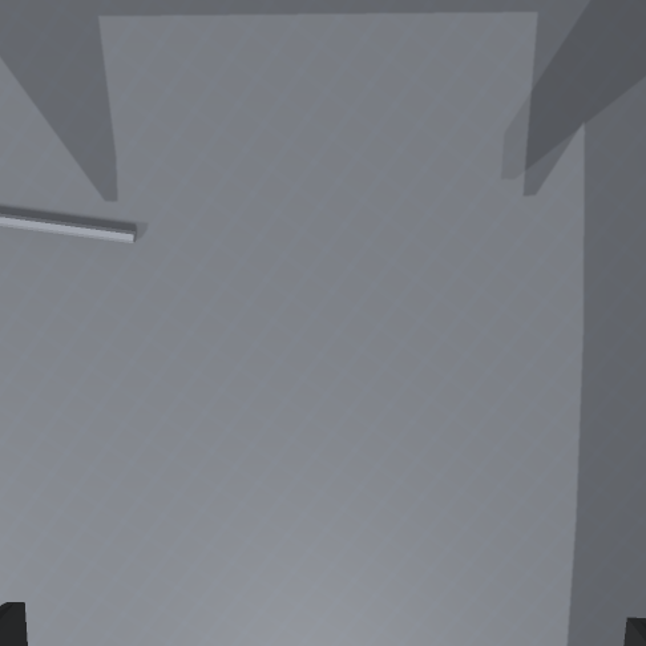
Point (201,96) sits 7.1 inches from the camera.
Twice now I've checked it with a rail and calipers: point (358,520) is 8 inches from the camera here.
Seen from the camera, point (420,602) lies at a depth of 8.2 inches.
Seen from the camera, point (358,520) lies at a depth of 8 inches.
